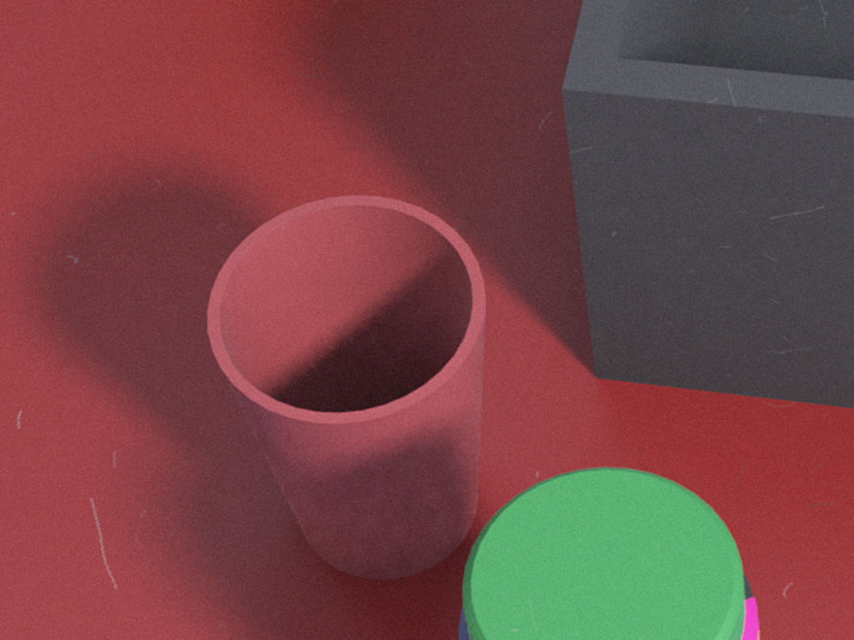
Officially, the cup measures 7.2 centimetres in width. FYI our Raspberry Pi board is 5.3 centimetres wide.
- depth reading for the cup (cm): 100.5
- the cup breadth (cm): 7.2
